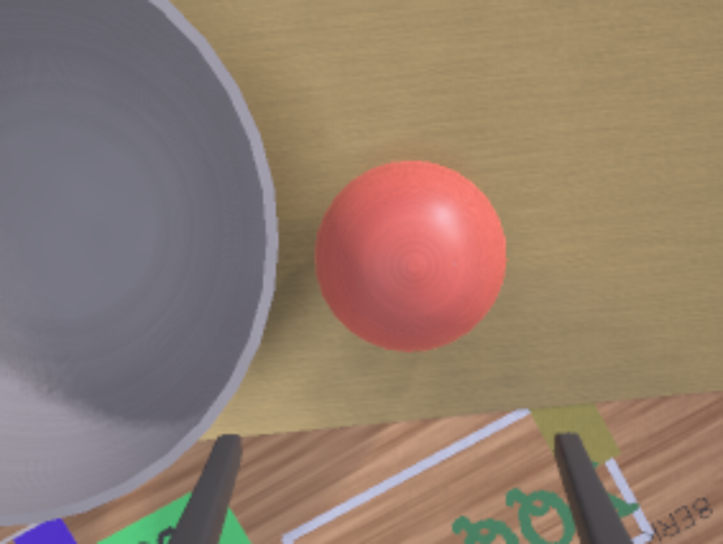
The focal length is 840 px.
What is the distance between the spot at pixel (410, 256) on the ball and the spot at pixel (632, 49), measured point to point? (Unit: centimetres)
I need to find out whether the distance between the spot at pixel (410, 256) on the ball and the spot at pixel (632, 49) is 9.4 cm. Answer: approximately 11.2 cm
